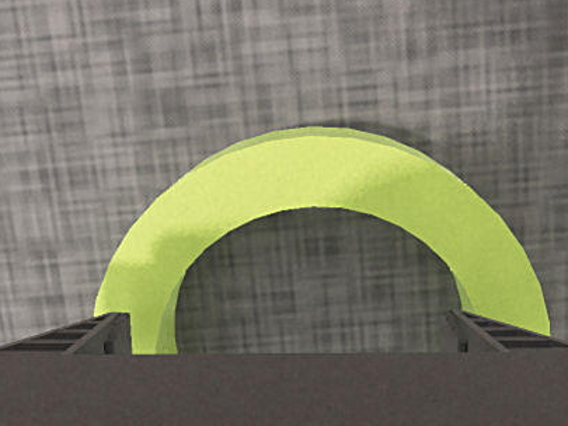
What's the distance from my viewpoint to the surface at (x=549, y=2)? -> 17.9 centimetres
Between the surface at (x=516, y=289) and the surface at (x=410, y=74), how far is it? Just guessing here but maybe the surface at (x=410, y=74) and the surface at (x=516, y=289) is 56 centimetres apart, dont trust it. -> 5.7 centimetres
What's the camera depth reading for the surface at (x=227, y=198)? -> 16.7 centimetres
